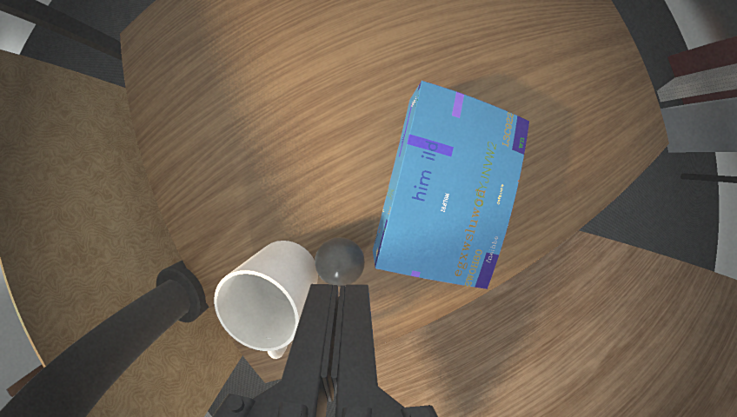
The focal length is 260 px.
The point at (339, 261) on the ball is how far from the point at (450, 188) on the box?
~13.3 centimeters.

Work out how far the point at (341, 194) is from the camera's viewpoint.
~31.5 centimeters.

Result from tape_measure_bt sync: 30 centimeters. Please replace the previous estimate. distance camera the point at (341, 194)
30 centimeters.

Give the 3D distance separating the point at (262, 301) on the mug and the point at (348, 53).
~31.3 centimeters.

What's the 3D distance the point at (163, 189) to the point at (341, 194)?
~25.6 centimeters.

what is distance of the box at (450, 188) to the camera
~23.6 centimeters.

